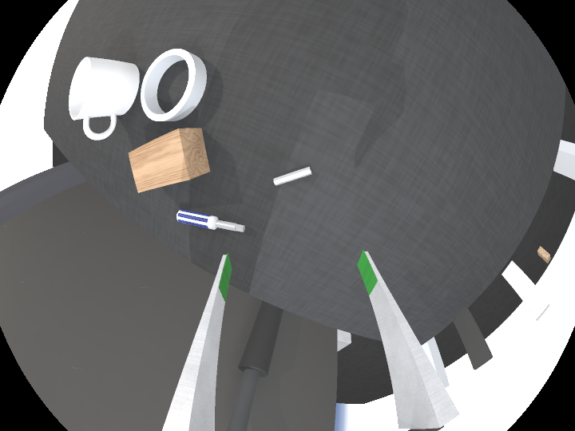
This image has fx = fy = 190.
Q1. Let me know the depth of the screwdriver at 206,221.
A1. about 22.3 cm

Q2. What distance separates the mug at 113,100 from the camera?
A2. about 14.8 cm

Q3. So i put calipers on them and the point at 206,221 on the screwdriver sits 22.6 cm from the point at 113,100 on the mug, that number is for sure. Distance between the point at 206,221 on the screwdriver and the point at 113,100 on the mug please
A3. 22.6 cm

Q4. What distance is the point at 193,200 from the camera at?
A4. about 23.3 cm

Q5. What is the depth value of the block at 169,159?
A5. about 16.9 cm

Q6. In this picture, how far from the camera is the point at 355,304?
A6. about 26.2 cm

